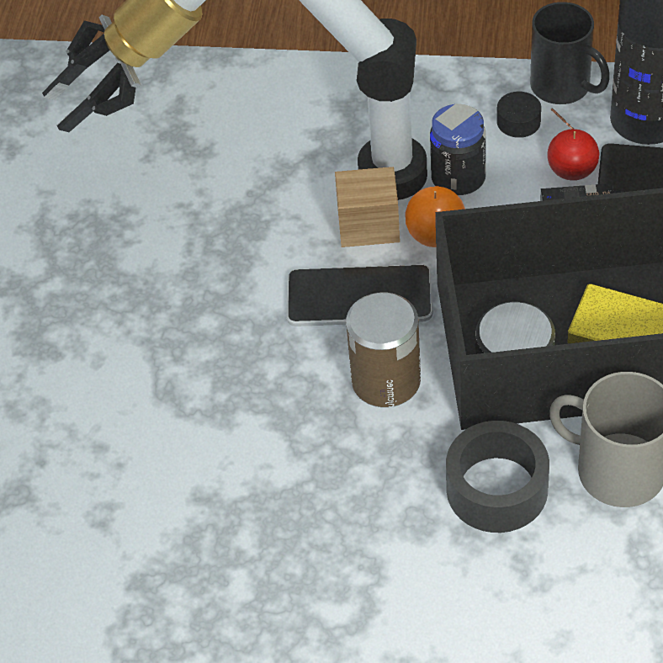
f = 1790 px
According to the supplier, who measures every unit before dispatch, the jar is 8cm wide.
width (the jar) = 8cm.
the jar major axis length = 14cm.
